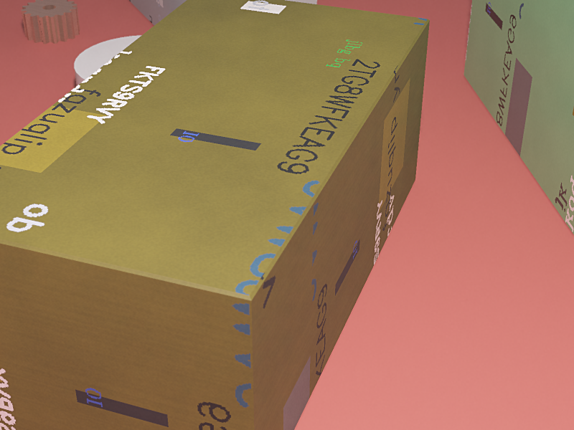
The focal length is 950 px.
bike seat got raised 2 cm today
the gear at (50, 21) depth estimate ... 55 cm
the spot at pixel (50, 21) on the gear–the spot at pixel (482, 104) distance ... 25 cm
